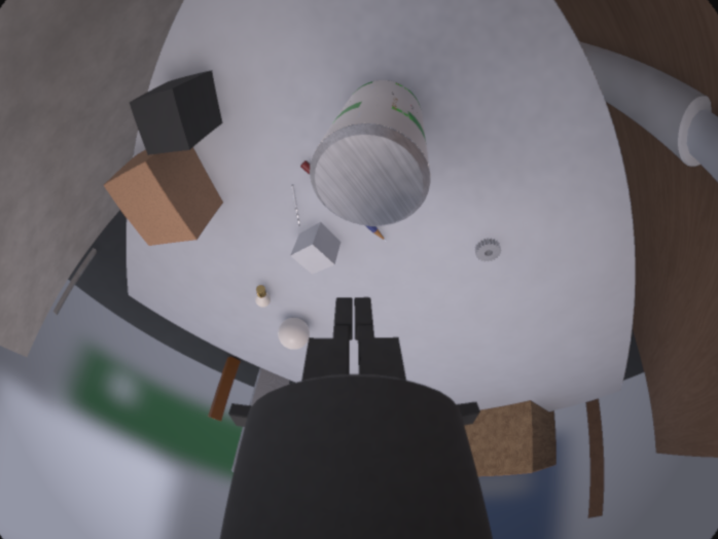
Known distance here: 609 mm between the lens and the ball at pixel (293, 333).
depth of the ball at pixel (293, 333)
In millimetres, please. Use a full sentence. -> The camera sees the ball at pixel (293, 333) at a depth of 609 mm.
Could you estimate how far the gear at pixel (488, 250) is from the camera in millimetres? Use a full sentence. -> Relative to the camera, the gear at pixel (488, 250) sits at a depth of 398 mm.
